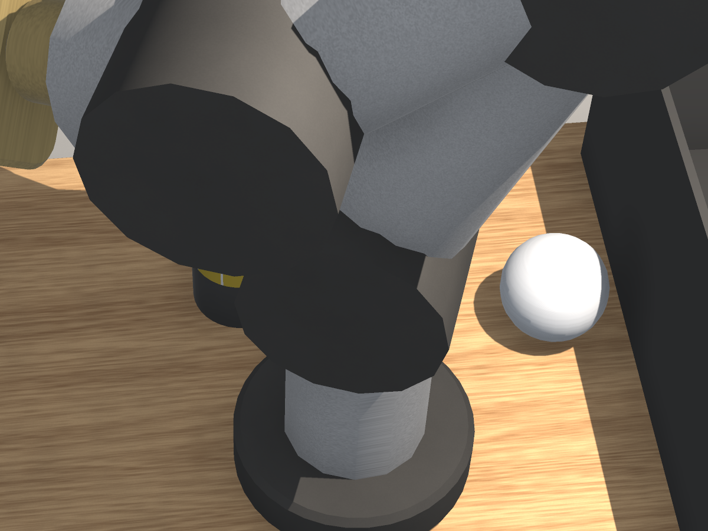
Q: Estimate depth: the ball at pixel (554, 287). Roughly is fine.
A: 102 cm
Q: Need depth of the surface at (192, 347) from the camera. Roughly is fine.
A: 105 cm
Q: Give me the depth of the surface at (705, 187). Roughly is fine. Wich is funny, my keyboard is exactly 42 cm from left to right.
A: 115 cm
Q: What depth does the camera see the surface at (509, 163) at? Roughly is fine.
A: 75 cm
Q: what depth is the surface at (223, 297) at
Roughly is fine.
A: 104 cm
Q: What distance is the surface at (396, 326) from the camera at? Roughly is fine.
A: 81 cm
